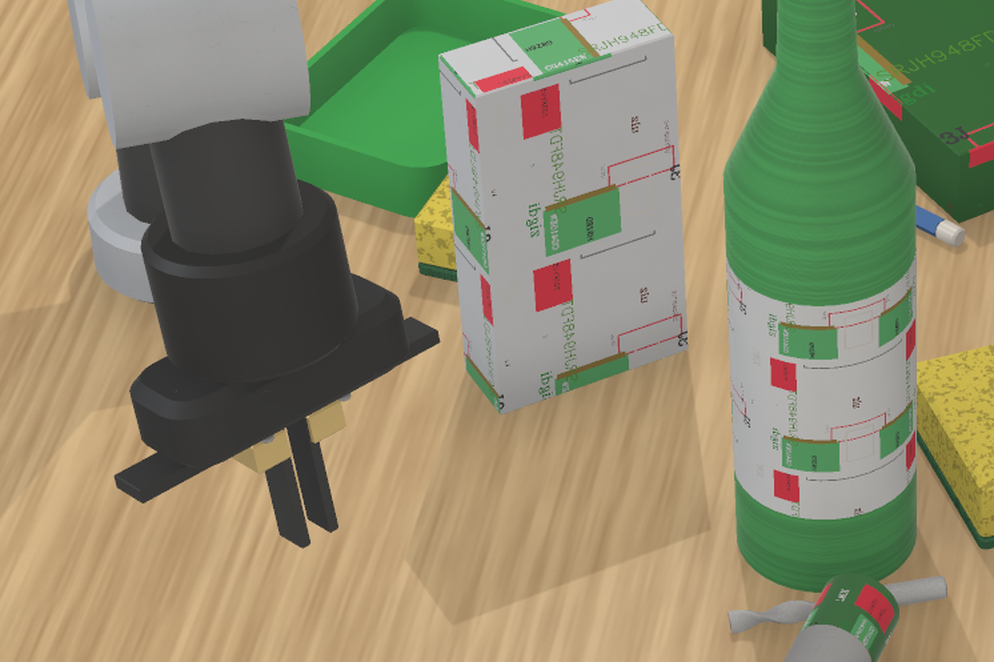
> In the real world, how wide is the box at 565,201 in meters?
0.1 m
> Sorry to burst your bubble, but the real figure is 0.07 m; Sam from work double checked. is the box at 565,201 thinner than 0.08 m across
Yes
